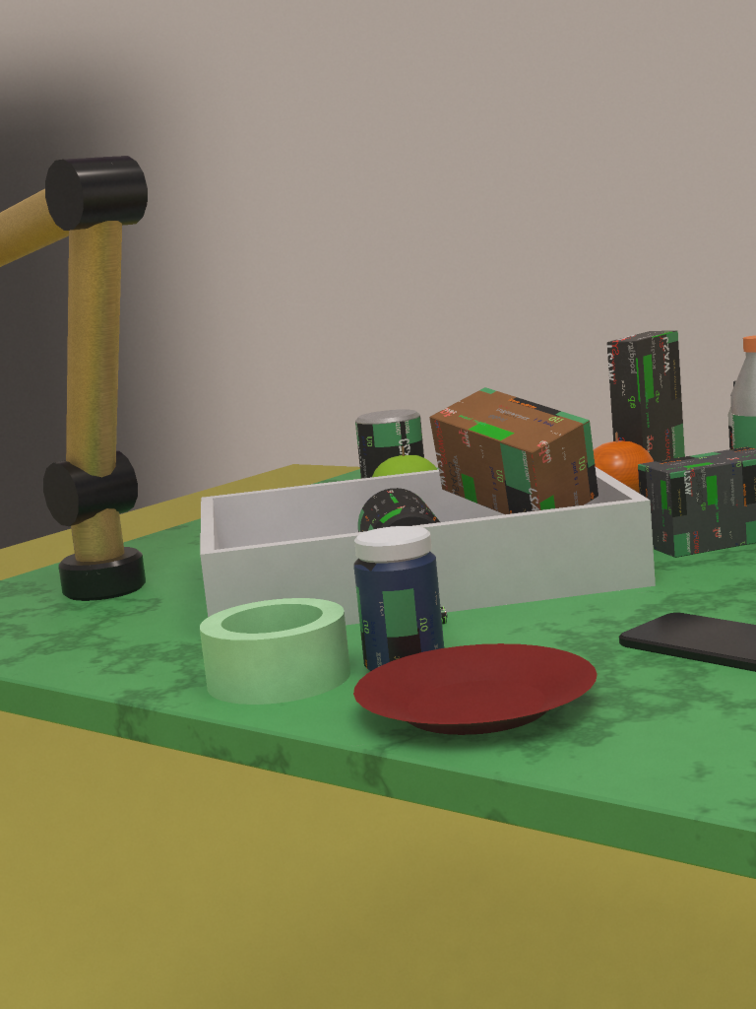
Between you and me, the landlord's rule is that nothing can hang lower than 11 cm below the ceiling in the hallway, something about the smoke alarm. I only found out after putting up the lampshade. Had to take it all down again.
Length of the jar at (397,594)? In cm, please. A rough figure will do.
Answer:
Around 10 cm
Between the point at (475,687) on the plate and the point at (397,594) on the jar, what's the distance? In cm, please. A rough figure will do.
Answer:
Around 9 cm
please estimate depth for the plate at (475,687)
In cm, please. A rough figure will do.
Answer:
Around 102 cm
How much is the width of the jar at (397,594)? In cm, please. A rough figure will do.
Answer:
Around 6 cm
